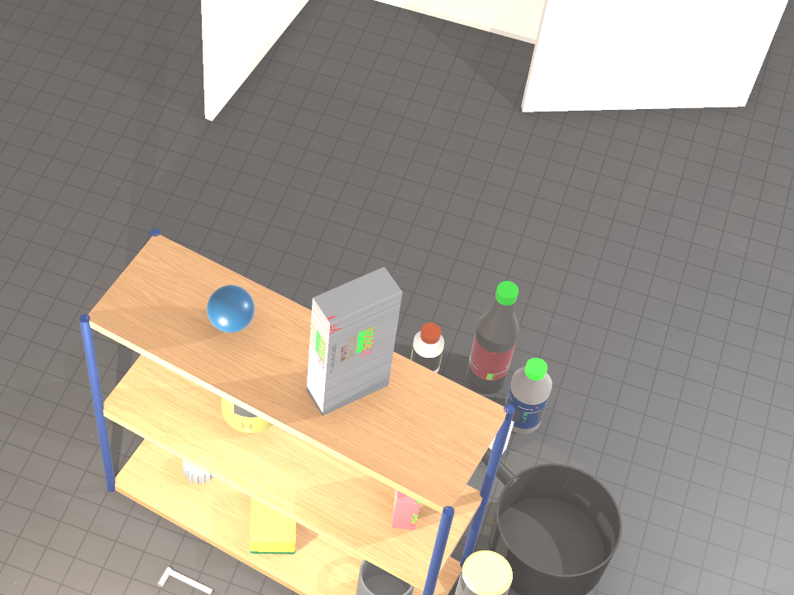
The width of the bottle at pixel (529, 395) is 0.06 m.
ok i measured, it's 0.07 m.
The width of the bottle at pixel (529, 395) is 0.07 m.
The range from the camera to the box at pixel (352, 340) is 1.95 m.
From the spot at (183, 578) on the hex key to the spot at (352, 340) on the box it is 0.74 m.
